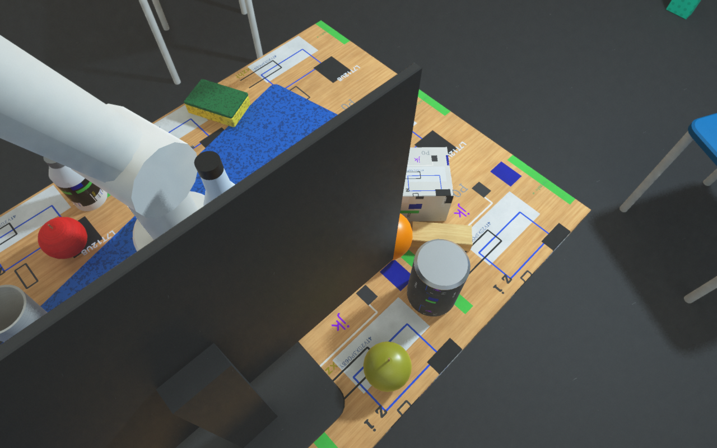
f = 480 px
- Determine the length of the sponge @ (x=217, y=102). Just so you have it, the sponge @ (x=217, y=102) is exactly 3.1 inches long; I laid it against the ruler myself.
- 3.1 inches end to end.
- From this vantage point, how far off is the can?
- That's 17.9 inches.
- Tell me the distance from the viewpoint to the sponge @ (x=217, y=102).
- The depth is 25.3 inches.
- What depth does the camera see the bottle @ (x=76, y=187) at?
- The camera is 21.4 inches from the bottle @ (x=76, y=187).
